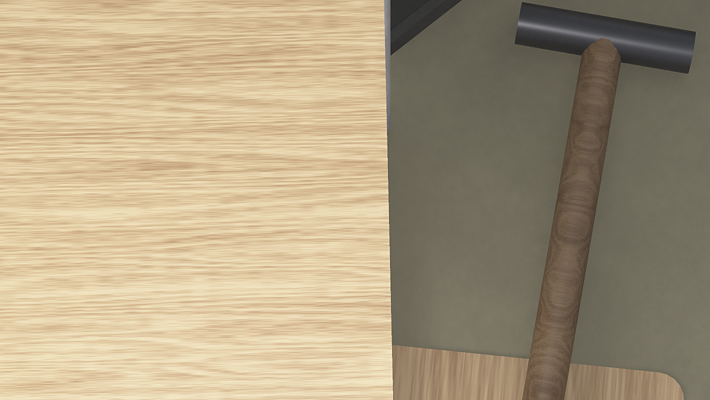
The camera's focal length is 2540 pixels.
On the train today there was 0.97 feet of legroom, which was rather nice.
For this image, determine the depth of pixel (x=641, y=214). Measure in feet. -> about 5.2 feet
